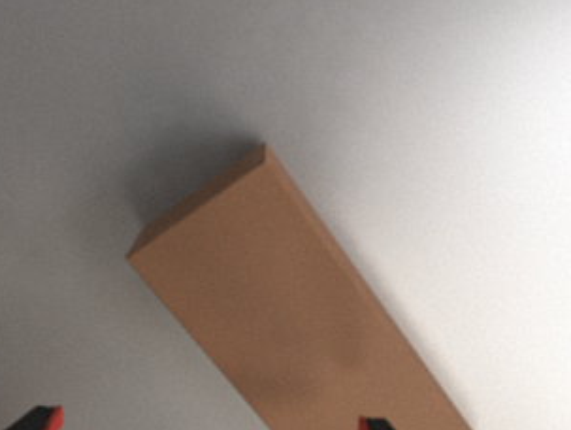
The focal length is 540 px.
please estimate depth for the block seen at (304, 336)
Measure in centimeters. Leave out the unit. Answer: 16.3
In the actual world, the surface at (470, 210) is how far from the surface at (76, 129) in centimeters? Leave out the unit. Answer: 13
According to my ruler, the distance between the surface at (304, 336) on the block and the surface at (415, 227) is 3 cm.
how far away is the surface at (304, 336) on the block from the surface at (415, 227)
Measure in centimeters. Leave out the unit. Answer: 3
